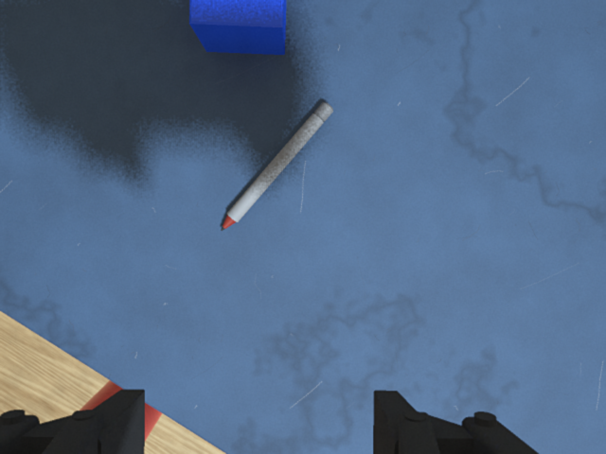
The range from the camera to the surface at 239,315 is 27.2 cm.
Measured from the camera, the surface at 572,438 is 27.9 cm away.
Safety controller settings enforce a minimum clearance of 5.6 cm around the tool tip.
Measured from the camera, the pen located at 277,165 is 25.9 cm away.
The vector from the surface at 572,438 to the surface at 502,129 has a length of 19.1 cm.
